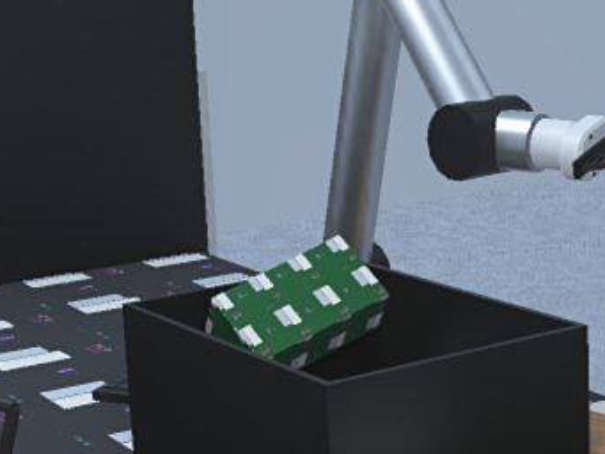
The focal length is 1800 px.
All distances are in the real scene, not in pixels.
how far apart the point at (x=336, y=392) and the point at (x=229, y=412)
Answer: 0.19 metres
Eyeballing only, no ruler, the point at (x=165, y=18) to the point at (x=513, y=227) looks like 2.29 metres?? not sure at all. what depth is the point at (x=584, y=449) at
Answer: 1.75 metres
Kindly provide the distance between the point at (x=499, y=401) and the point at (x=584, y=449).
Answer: 0.12 metres
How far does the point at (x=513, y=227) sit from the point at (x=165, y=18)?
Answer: 3.91 metres
